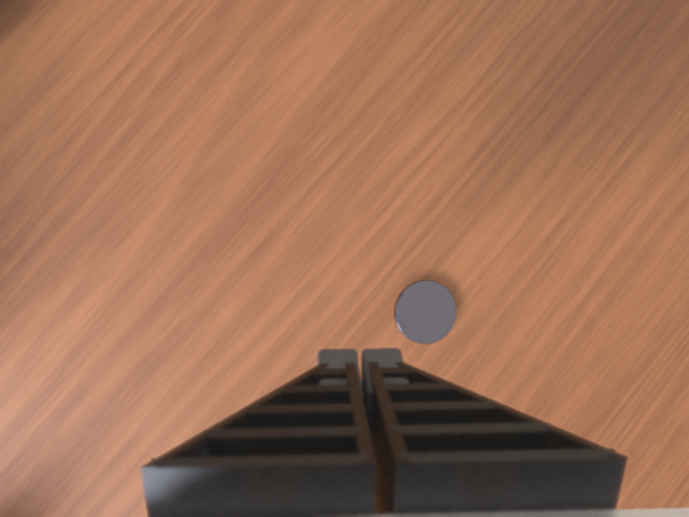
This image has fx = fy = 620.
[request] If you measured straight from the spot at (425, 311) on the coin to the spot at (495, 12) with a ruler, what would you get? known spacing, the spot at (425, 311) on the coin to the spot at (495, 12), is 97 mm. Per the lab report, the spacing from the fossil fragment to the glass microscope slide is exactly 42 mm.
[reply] 97 mm.
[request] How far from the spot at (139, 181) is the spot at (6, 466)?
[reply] 89 mm.
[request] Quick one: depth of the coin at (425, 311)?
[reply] 193 mm.
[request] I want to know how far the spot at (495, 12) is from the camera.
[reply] 196 mm.
